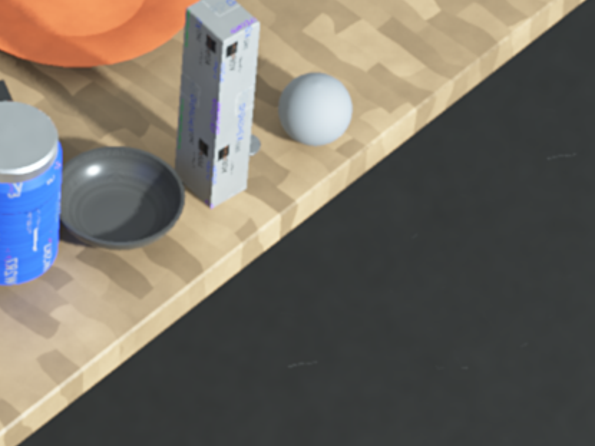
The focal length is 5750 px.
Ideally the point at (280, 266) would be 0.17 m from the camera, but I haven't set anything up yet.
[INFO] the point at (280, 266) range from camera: 5.32 m
